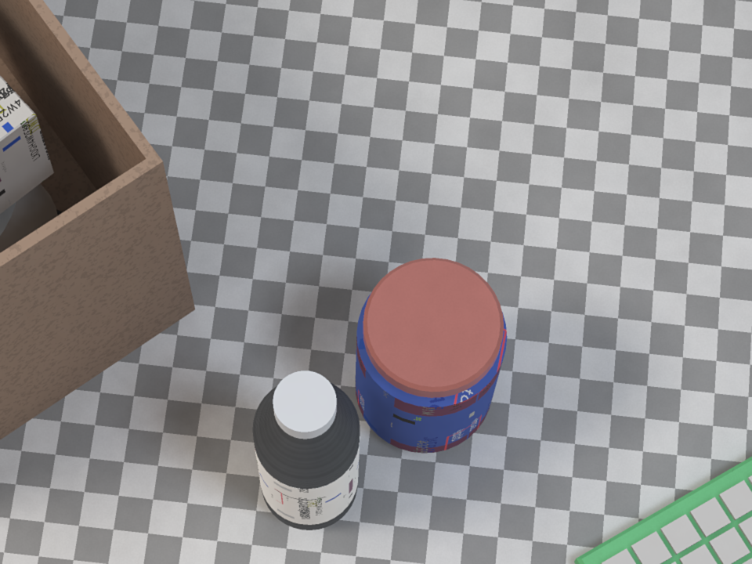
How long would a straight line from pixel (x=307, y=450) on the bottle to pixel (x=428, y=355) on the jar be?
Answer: 3.3 inches.
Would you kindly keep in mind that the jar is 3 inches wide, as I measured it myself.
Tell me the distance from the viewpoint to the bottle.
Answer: 38.2 inches.
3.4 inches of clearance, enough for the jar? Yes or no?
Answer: Yes.
